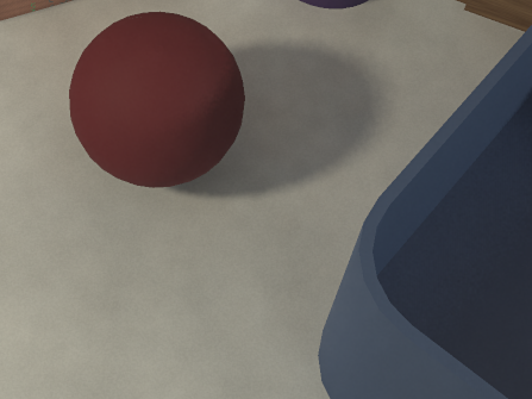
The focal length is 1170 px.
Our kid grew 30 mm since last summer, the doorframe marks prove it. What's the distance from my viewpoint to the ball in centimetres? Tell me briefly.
Maybe 41.2 cm.
